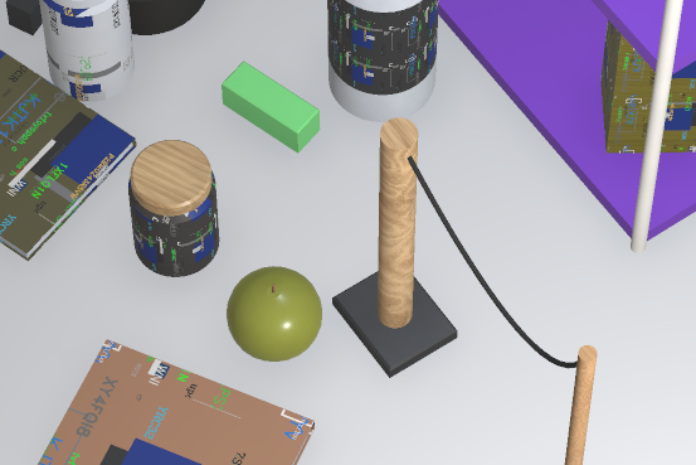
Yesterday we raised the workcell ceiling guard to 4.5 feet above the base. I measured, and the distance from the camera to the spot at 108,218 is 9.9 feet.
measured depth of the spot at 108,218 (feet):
9.9
